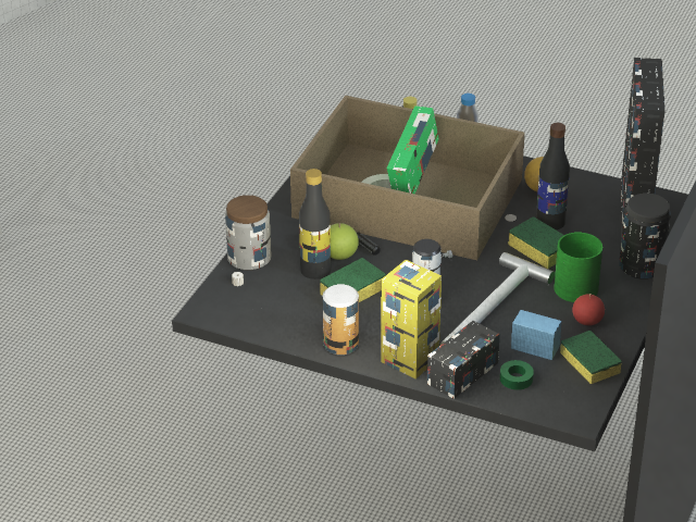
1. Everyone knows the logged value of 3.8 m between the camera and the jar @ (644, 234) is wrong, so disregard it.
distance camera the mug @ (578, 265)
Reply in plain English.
About 3.36 m from the camera.
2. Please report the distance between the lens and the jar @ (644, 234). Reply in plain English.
The jar @ (644, 234) sits about 3.4 m away.
